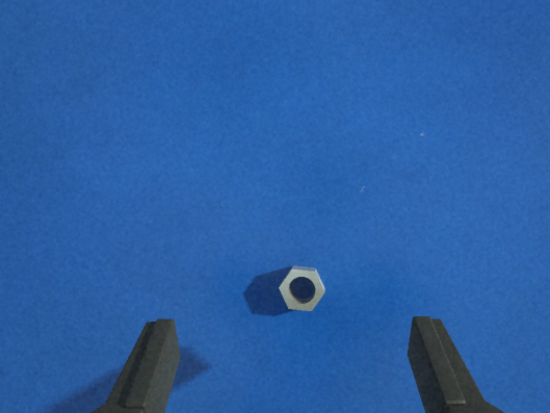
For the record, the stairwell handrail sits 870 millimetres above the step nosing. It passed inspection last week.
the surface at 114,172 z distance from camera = 192 millimetres
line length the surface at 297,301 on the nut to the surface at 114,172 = 95 millimetres
